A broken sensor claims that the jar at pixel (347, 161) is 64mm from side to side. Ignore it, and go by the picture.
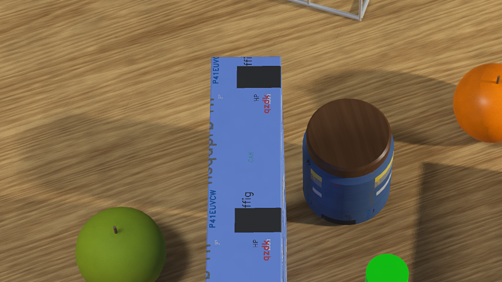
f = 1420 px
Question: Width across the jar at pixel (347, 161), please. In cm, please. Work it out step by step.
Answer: Depth ≈ 120.6 cm
Endpoints: (302, 161), (392, 161)
Apparent size = 392 − 302 = 90 px
Physical size = depth × apparent size / focal length = 120.6 × 90 / 1420 = 7.6 cm
